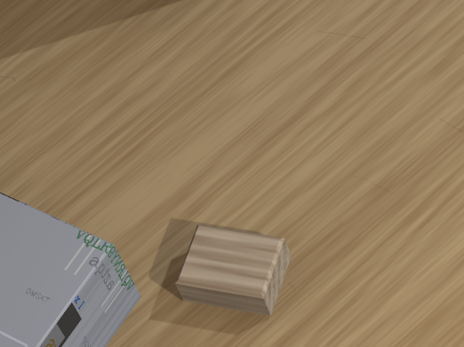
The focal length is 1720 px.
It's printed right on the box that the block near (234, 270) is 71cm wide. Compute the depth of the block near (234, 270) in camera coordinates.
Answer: approx. 67.8cm
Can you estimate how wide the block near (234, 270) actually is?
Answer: That 71cm doesn't fit this picture. I'd estimate 4cm.
